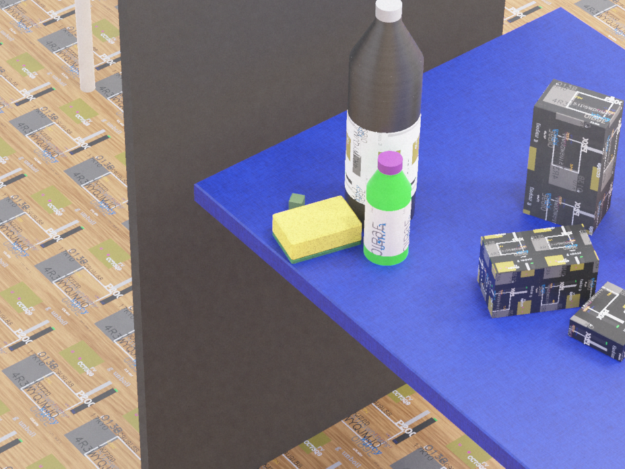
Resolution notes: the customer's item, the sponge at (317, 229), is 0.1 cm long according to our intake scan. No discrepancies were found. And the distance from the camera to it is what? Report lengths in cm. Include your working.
0.1 cm can't be right, so I'll go by the picture.
Real span: about 10.1 cm
Endpoints: (277, 240), (357, 218)
Span in pixels = sqrt((357 - 277)^2 + (240 - 218)^2) = 83 px
Focal length: about 2230 px
Depth = focal length * real span / span in pixels = 2230 * 10.1 / 83 = 271.4 cm
